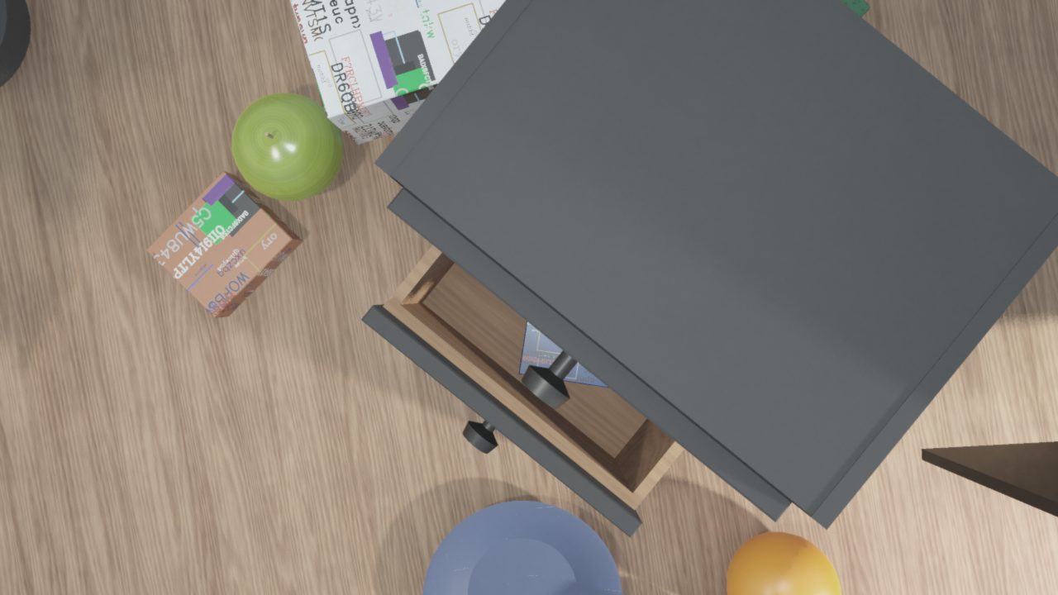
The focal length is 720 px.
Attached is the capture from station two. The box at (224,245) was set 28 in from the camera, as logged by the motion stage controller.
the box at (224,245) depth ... 28 in
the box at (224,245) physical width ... 4.5 in
